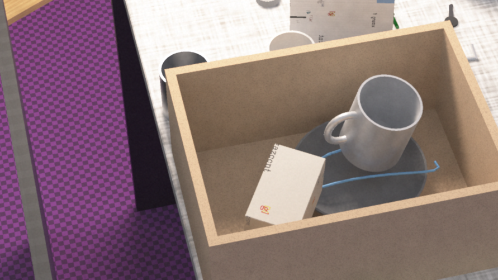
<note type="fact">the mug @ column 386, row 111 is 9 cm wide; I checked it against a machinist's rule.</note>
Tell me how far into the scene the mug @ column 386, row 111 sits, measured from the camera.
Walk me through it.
Physical span = 9.0 cm (given)
Edges: (354, 101), (406, 145)
Span in pixels = √((406 - 354)² + (145 - 101)²) = 68 px
Focal length ≈ 1480 px
Depth = focal length × physical span / span in pixels = 1480 × 9.0 / 68 = 195.9 cm
